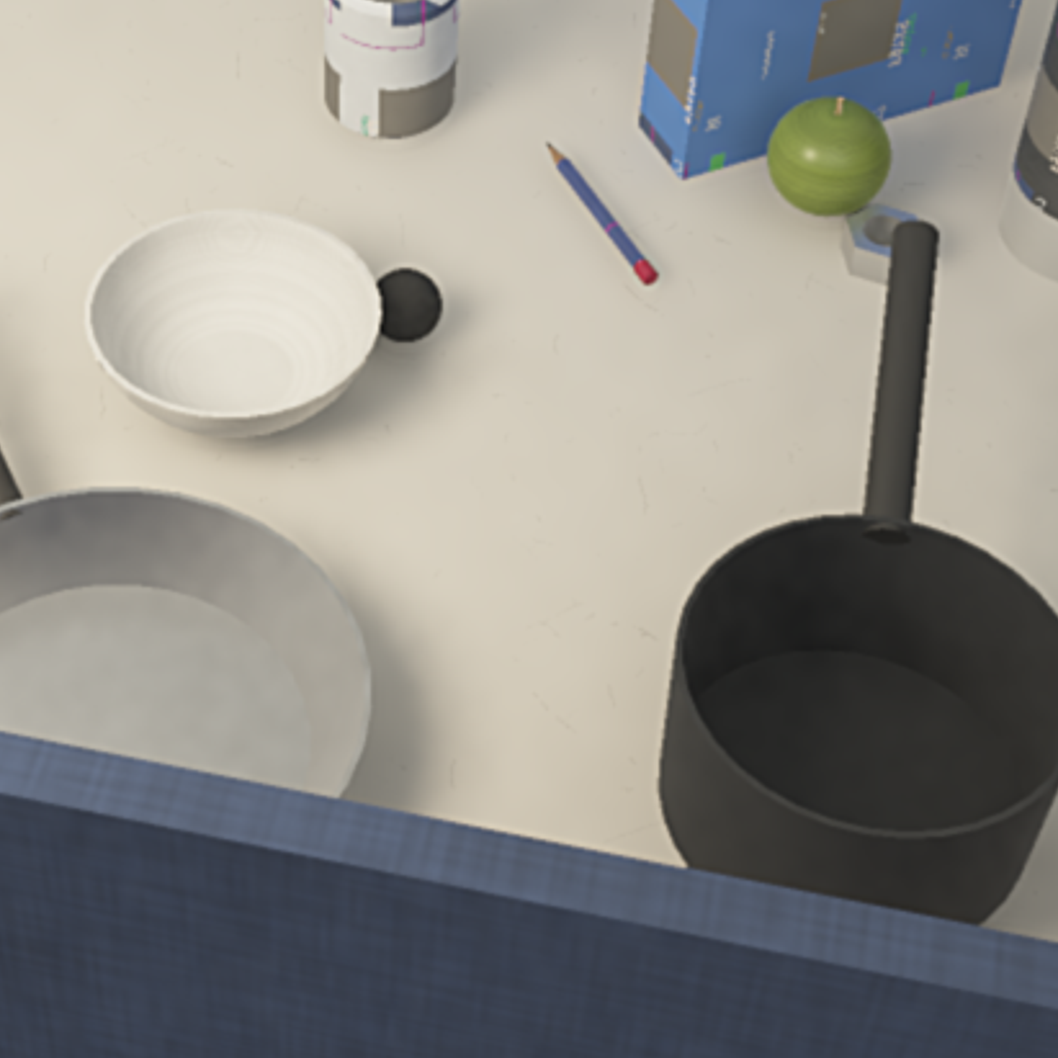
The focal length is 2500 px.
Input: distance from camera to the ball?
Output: Roughly 128.7 cm from the viewpoint.
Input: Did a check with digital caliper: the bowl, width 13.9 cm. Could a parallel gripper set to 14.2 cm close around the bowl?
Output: Yep.
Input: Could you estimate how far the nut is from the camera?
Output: It's 125.2 cm away.
